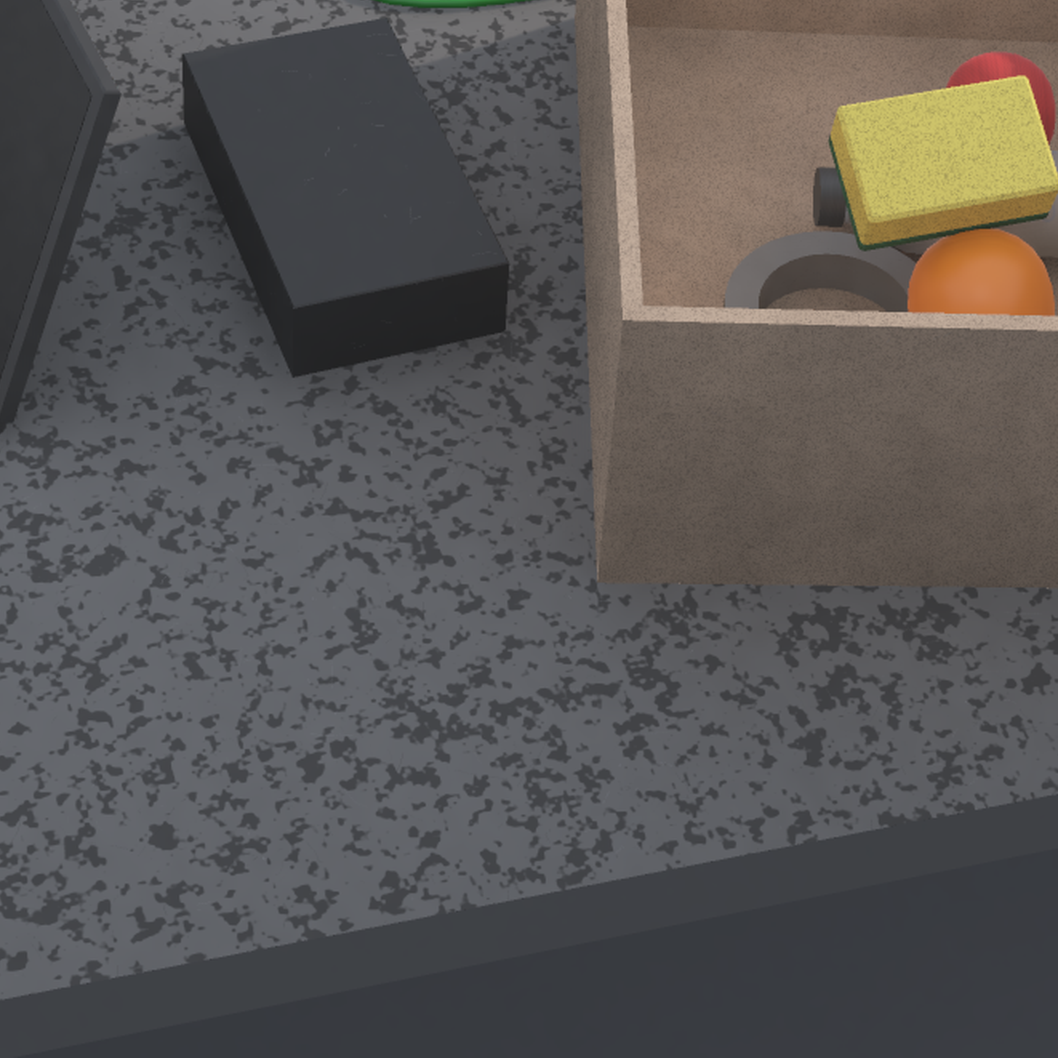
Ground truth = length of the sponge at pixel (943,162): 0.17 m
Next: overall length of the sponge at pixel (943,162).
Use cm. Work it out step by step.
True size = 17.0 cm (your figure)
No estimate is needed, so the answer is 17.0 cm.
